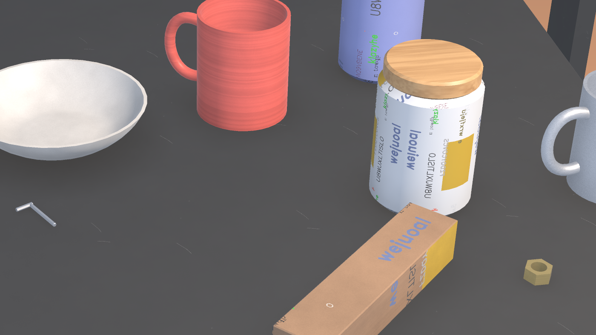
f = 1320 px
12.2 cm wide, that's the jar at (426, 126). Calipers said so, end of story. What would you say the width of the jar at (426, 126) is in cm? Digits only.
12.2
